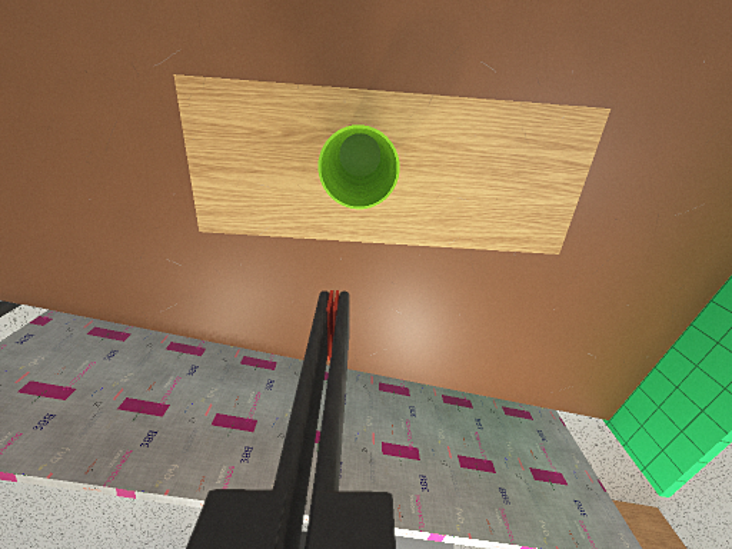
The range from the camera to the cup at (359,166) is 48 cm.
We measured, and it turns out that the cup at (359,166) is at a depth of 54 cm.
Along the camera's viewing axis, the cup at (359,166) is 54 cm out.
